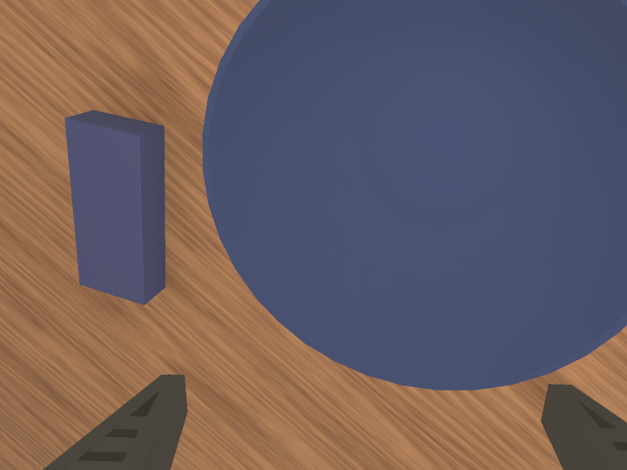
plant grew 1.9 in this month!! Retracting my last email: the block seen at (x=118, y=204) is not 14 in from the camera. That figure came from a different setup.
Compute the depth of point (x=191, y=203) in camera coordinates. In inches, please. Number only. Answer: 11.8
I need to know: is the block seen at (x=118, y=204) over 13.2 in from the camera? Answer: no
